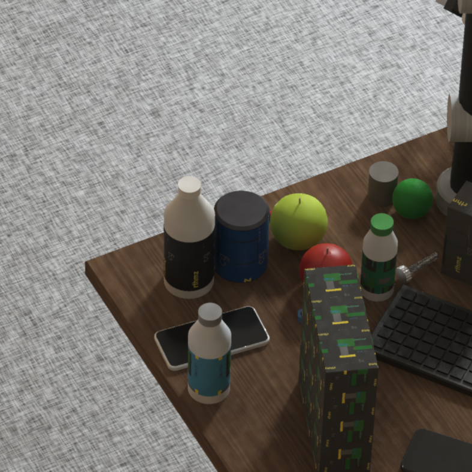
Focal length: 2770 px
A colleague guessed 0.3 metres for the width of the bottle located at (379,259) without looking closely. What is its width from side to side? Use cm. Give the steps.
Depth ≈ 366.4 cm
Edges: (362, 256), (396, 258)
Size in the image = √((396 - 362)² + (258 - 256)²) = 34 px
Physical size = depth · size in the image / focal length = 366.4 · 34 / 2770 = 4.5 cm
